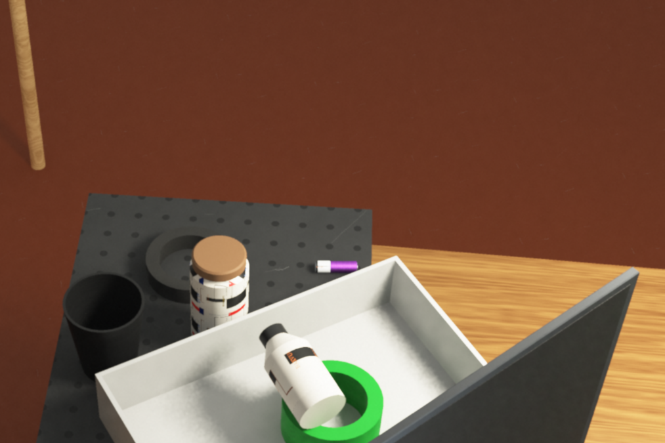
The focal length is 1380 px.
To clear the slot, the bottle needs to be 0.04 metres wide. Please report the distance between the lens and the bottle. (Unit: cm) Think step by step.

Real size ~ 5.4 cm
Endpoints: (276, 387), (319, 359)
Size in the image = sqrt((319 - 276)**2 + (387 - 359)**2) = 51 px
Depth = focal length * real size / size in the image = 1380 * 5.4 / 51 = 146.1 cm
